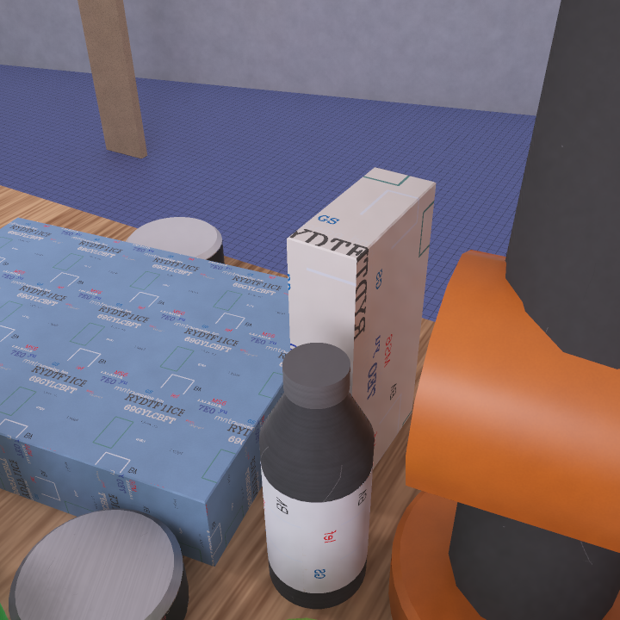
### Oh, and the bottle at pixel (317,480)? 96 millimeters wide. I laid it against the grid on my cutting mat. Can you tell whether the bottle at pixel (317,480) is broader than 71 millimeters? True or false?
True

